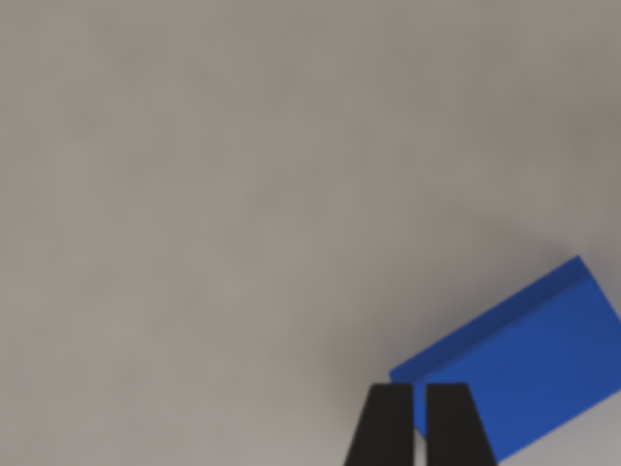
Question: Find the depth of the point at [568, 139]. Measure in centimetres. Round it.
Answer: Roughly 25 cm.

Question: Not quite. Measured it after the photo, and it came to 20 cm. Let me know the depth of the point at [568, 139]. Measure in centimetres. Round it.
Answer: 20 cm.

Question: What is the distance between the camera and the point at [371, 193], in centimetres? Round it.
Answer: Roughly 20 cm.

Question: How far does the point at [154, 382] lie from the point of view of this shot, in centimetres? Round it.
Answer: Roughly 22 cm.

